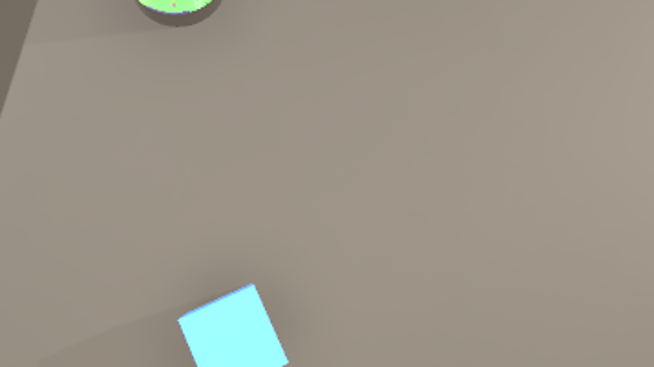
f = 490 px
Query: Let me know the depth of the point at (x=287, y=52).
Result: 298 millimeters or so.
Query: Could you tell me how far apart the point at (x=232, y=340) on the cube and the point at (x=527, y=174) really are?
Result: My estimate is 195 millimeters.
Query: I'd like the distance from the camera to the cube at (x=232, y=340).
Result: About 226 millimeters from the camera.
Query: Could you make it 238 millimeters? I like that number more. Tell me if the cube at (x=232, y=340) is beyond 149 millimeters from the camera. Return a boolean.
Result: True
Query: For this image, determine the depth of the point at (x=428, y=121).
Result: The depth is 305 millimeters.
